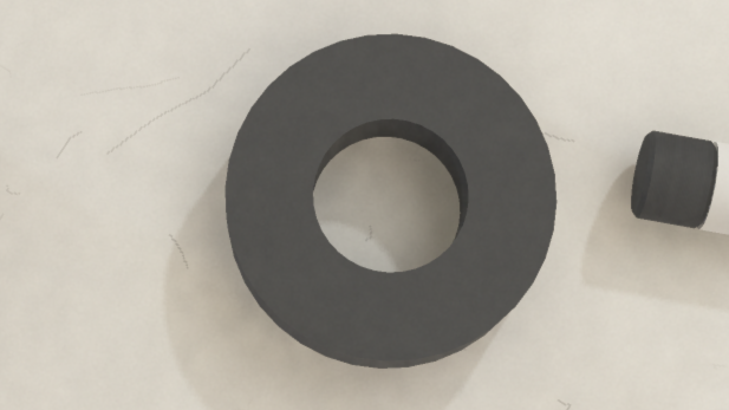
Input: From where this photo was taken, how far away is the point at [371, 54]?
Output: 41.7 centimeters
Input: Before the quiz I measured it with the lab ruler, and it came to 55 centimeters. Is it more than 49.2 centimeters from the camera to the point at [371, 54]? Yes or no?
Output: yes
